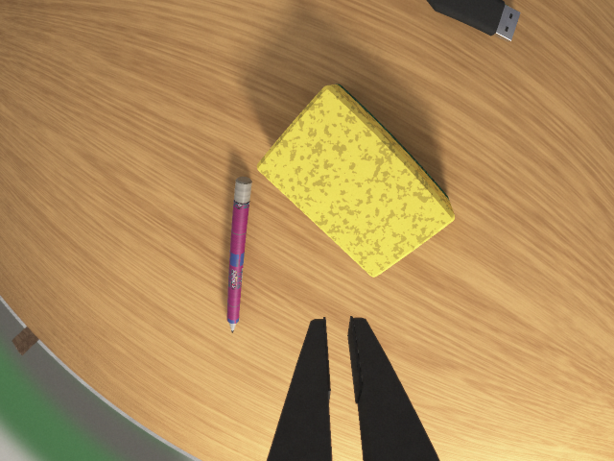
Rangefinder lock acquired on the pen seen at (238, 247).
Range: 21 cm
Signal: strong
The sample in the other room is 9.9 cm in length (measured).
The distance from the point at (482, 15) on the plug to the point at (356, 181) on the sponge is 10.6 cm.
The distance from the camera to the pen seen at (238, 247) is 21 cm.
